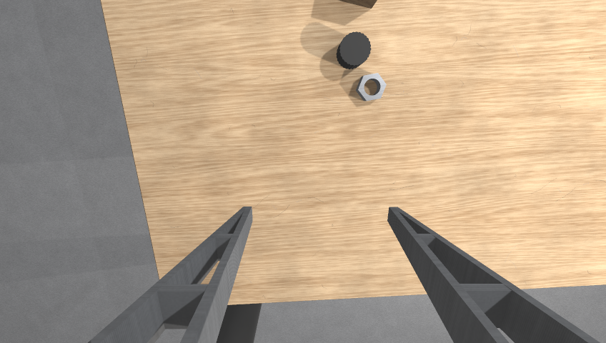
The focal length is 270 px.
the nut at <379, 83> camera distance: 0.282m
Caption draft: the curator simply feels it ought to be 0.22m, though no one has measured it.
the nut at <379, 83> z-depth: 0.282m
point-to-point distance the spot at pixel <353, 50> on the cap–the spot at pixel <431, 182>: 0.175m
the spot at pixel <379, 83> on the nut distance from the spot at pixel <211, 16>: 0.186m
